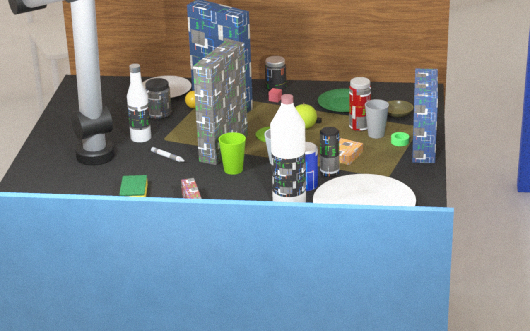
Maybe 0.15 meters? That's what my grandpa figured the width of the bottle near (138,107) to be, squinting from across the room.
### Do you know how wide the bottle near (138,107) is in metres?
0.06 meters or so.

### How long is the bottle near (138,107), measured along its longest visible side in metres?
Around 0.24 meters long.

